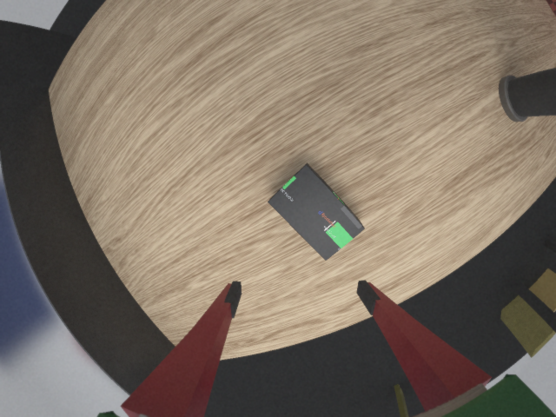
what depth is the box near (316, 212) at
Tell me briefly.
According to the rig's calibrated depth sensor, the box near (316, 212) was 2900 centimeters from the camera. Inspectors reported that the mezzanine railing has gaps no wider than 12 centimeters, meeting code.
It looks closer to 27.4 centimeters, so I'd double-check that 2900 centimeters.

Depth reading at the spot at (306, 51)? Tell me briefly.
25.8 centimeters.

